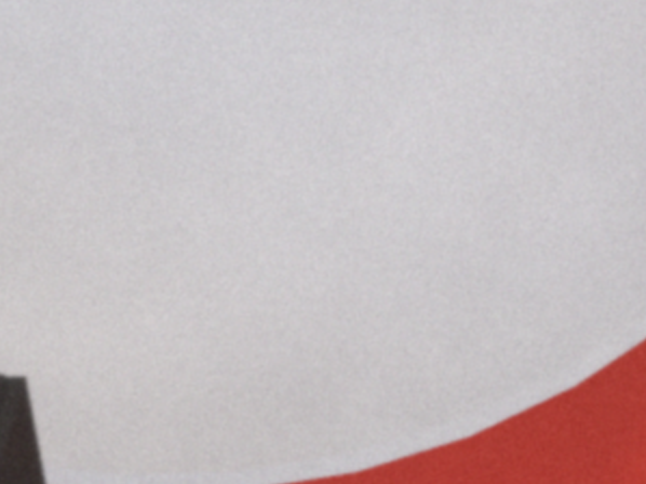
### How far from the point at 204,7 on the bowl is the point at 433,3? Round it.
3 centimetres.

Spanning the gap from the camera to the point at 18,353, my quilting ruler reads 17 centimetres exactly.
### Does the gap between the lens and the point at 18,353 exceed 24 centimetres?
Nope.

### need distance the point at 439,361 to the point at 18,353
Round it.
5 centimetres.

